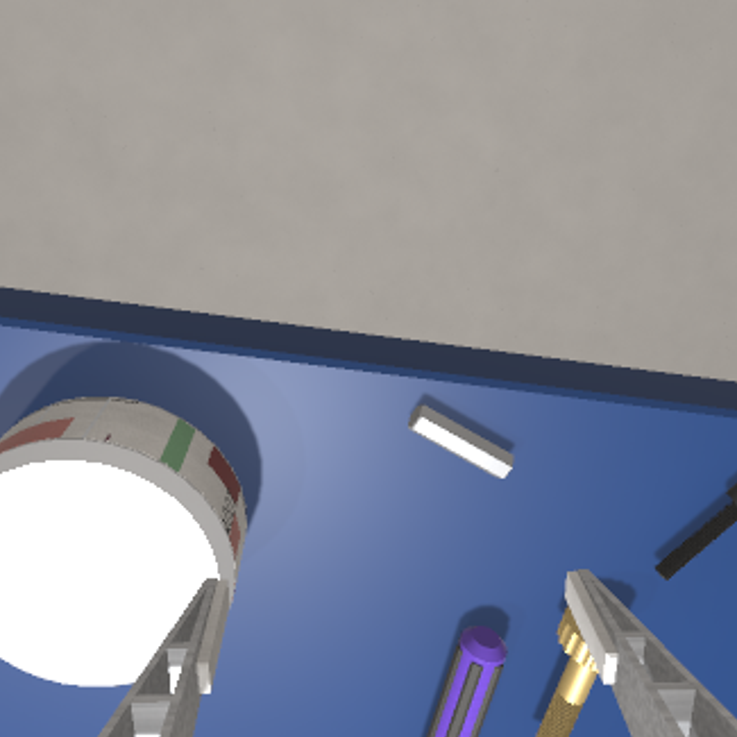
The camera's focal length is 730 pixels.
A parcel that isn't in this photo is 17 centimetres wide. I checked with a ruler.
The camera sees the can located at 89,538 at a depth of 20.3 centimetres.
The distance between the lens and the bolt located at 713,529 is 24.3 centimetres.
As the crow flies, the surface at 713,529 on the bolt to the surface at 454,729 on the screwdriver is 11 centimetres.
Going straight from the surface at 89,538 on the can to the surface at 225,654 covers 8.7 centimetres.
